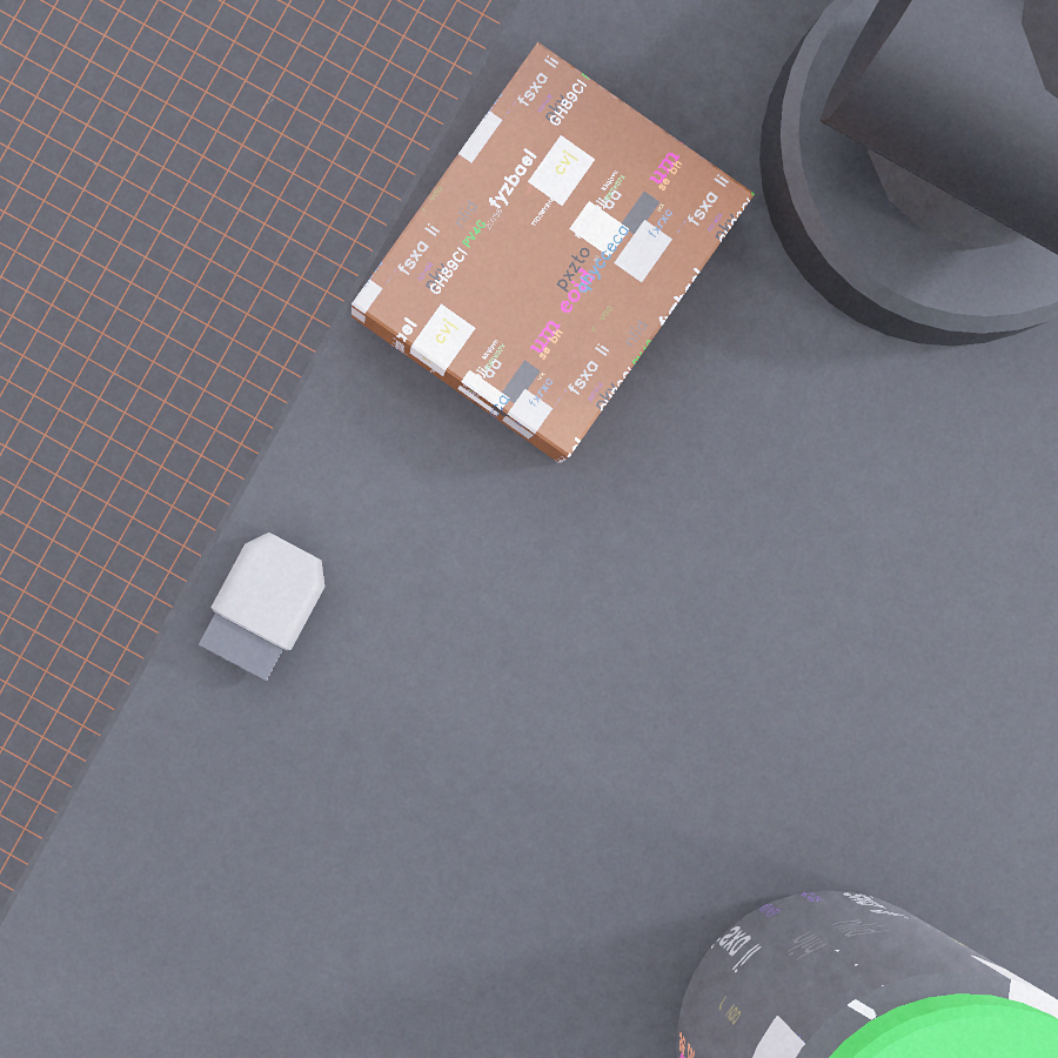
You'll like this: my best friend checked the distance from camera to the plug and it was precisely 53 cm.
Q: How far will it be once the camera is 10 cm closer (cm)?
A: 43 cm
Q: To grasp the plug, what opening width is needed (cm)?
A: 2.5 cm
